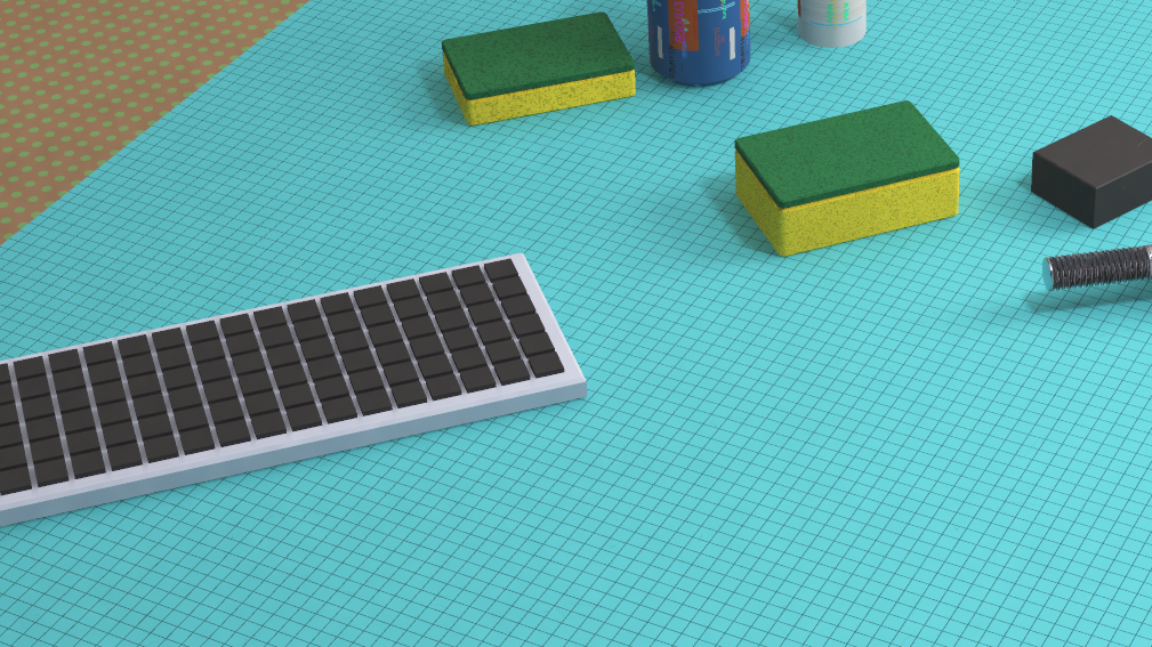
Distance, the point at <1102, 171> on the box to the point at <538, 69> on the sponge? Roughly 0.36 m
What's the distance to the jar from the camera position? Roughly 1.7 m
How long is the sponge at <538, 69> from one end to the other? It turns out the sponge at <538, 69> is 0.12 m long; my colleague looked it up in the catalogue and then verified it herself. 0.12 m
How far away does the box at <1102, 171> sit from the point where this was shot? Roughly 1.65 m
